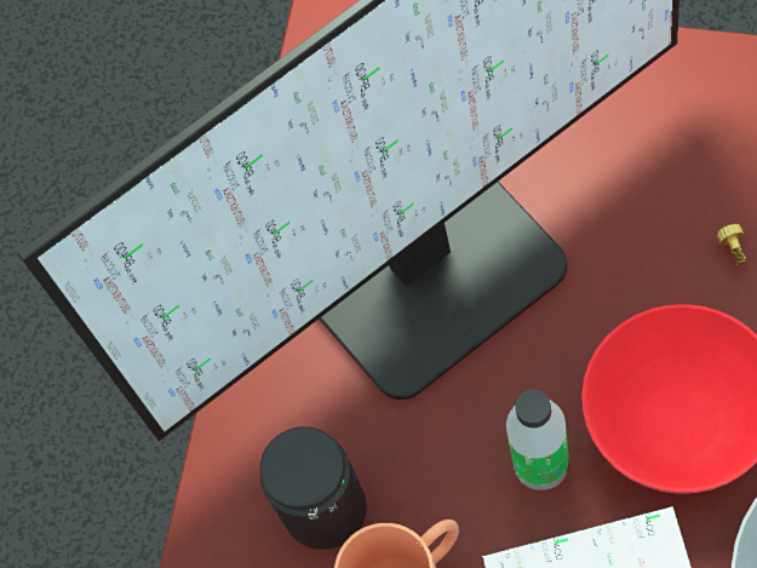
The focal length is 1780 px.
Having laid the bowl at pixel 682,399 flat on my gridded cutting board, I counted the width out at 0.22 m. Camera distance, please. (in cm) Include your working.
True span ≈ 22.0 cm, as given
Edges: (614, 330), (751, 467)
Span in pixels = √((751 - 614)² + (467 - 330)²) = 194 px
Distance = focal length · true span / span in pixels = 1780 · 22.0 / 194 = 201.9 cm
